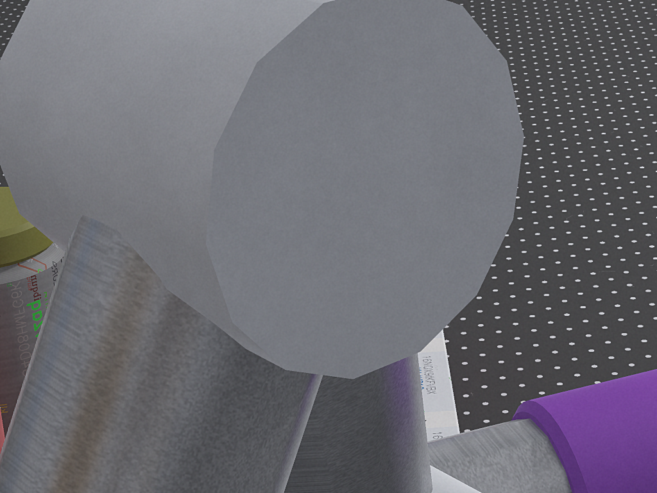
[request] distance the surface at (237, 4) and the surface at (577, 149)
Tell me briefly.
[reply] Around 821 millimeters.
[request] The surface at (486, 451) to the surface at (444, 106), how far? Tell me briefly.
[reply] Around 216 millimeters.
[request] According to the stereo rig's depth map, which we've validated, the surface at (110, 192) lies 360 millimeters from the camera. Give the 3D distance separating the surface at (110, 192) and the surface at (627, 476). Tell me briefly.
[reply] I get 244 millimeters.
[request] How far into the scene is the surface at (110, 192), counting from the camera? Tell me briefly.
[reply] No need to estimate: it's 360 millimeters.
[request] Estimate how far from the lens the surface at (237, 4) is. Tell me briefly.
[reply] The camera is 350 millimeters from the surface at (237, 4).
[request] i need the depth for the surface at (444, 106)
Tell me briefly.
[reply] Depth: 361 millimeters.
